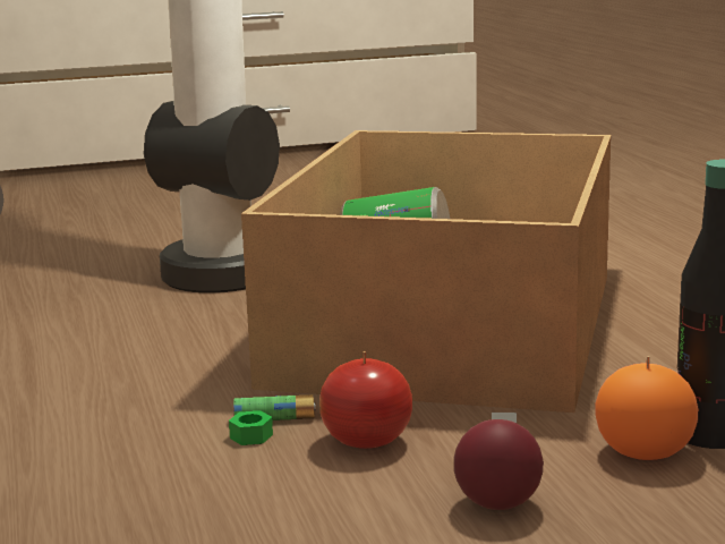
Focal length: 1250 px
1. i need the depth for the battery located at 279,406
It's about 43.1 inches away.
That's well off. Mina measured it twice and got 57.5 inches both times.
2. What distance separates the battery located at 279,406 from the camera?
It's 57.5 inches.
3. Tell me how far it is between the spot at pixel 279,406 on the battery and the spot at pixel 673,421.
I get 17.7 inches.
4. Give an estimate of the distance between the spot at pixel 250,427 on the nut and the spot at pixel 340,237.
9.8 inches
